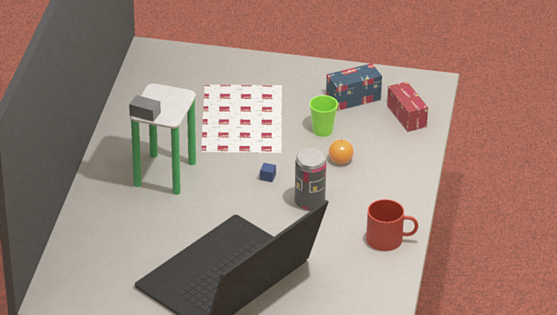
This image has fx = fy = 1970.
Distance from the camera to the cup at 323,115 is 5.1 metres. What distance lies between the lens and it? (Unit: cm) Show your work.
Depth ≈ 510.0 cm (given)
There's nothing to calculate: the depth is 510.0 cm.
